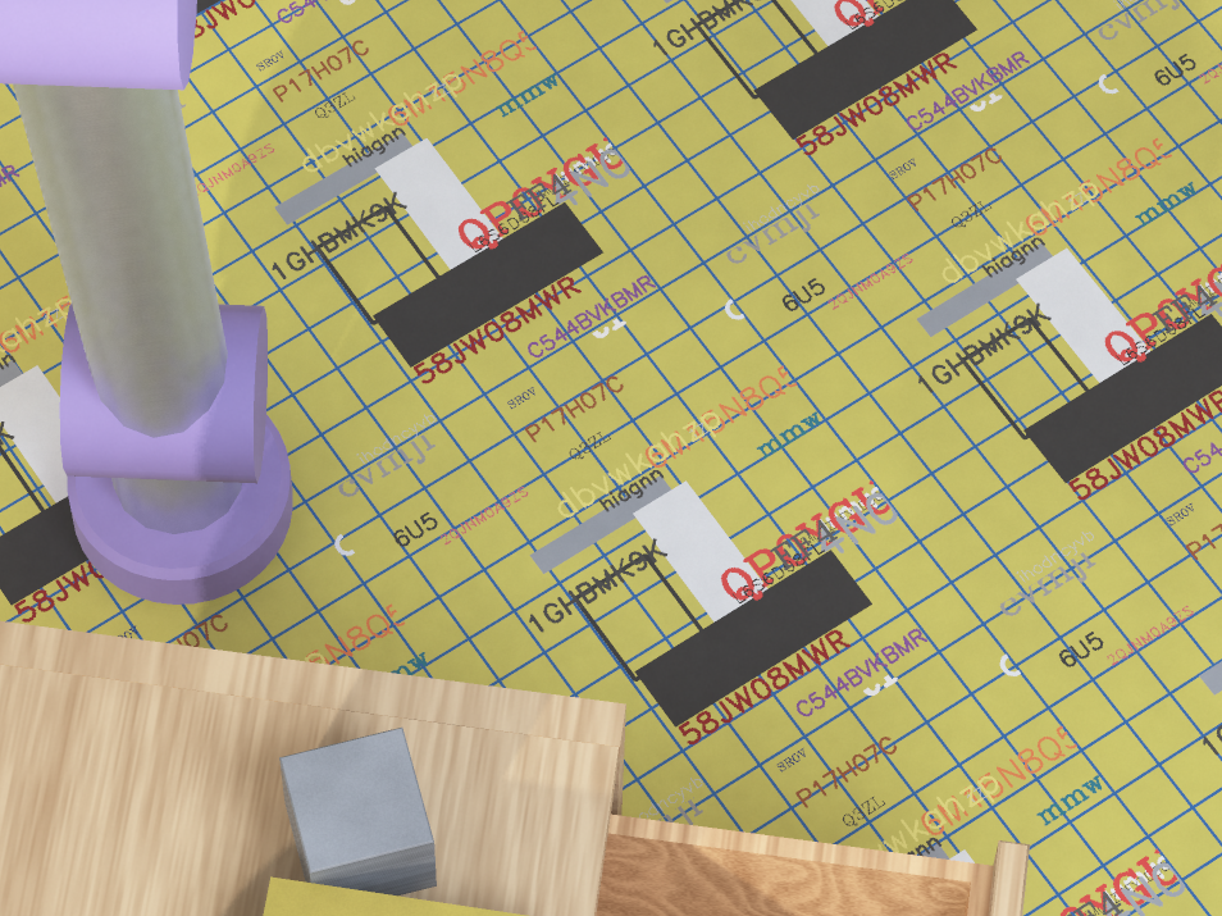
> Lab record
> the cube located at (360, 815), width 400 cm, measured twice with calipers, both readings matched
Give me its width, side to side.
It looks closer to 5 cm, so I'd double-check that 400 cm.
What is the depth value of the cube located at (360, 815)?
about 185 cm
